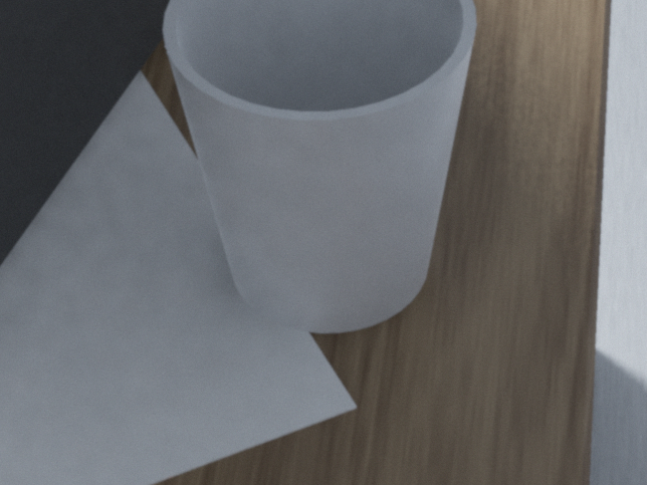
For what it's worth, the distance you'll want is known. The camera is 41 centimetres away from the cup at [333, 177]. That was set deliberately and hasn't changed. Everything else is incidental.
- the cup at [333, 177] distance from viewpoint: 41 centimetres
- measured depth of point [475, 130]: 50.3 centimetres
